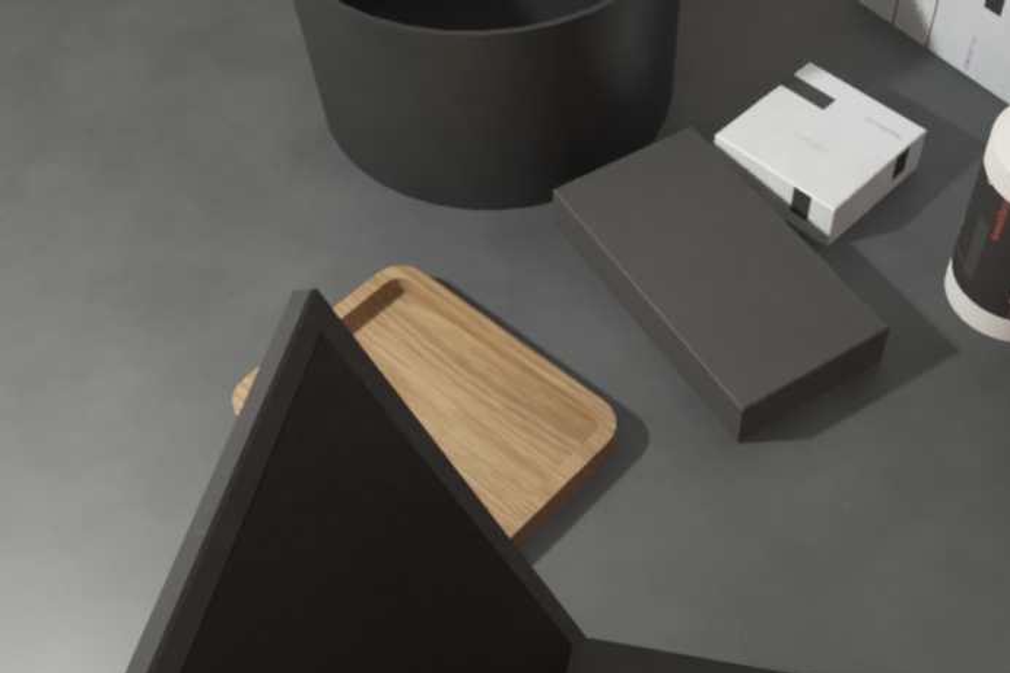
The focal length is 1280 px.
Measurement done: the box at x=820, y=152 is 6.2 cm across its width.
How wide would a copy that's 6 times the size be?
37.2 cm
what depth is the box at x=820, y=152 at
50.2 cm
